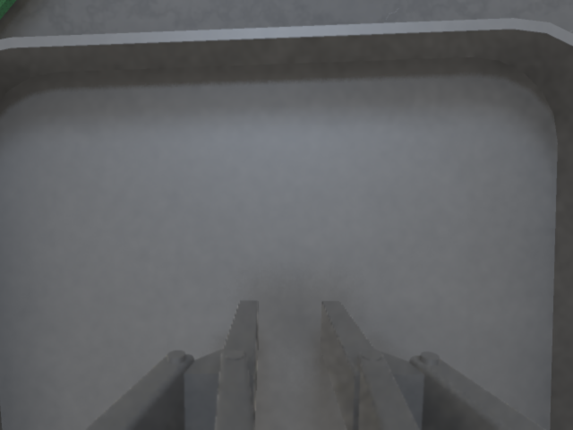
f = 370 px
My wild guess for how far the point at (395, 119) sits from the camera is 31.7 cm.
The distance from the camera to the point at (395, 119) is 16.5 cm.
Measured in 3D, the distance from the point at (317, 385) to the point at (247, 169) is 10.4 cm.
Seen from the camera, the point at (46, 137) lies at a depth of 16.1 cm.
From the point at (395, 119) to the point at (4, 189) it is 17.8 cm.
